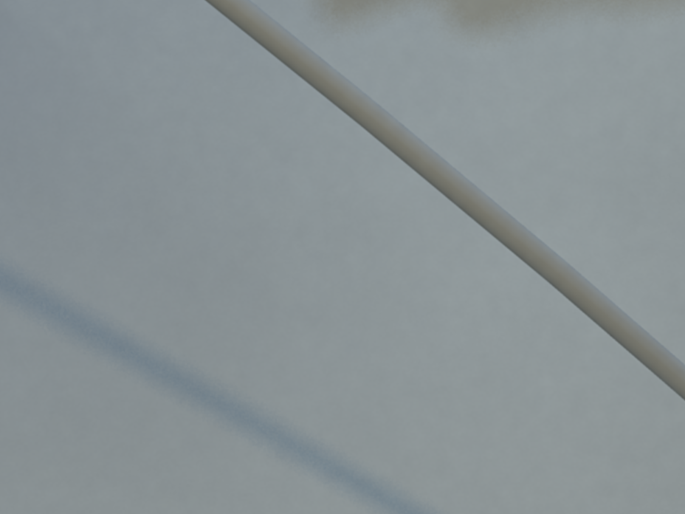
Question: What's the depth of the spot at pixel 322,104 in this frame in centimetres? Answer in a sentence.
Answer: The camera is 62.2 cm from the spot at pixel 322,104.

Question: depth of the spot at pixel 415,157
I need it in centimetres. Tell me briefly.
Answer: Estimated at 40.1 cm.

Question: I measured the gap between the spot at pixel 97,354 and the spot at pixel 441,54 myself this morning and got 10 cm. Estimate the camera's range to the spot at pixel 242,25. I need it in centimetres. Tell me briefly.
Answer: 36.1 cm from the camera.

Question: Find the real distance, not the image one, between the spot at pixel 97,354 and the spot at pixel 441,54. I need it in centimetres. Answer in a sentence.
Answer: I get 10 cm.

